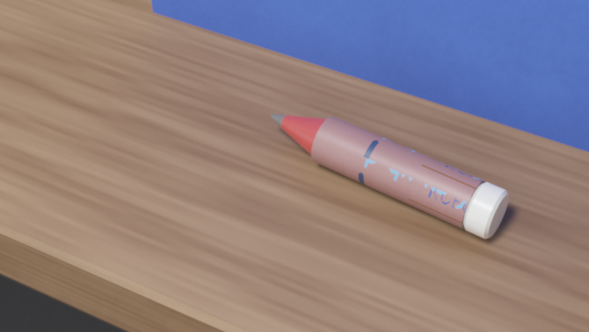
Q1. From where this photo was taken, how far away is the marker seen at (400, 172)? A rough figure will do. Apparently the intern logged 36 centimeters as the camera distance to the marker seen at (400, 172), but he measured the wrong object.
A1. The distance between the lens and the marker seen at (400, 172) is 33 centimeters.

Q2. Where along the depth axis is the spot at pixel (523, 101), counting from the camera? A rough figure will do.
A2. The range from the camera to the spot at pixel (523, 101) is 35 centimeters.

